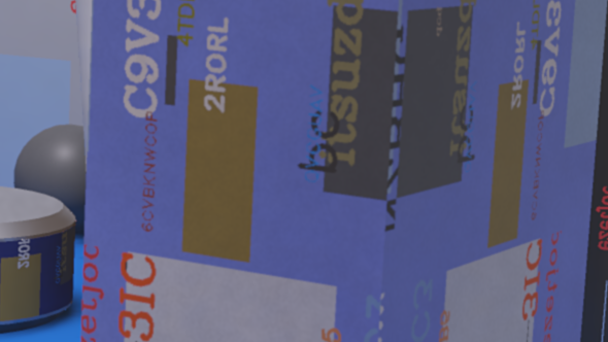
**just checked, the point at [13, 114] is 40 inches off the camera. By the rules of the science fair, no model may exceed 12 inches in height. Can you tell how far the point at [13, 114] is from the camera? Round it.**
No need to estimate: it's 40 inches.

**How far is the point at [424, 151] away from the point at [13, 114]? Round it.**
It comes to 26 inches.

